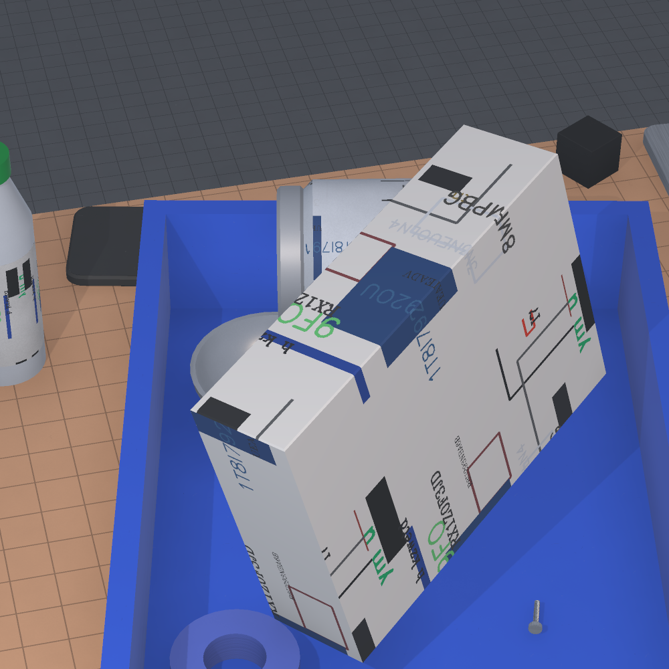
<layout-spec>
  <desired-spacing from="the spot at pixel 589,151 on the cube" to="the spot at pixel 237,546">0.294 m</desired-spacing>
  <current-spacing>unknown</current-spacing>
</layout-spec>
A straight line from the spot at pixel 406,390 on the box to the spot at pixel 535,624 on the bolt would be 0.17 m long.
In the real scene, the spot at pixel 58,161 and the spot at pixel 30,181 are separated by 0.053 m, point to point.
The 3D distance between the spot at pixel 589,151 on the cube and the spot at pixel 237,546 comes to 0.399 m.
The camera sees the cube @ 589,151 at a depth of 1.477 m.
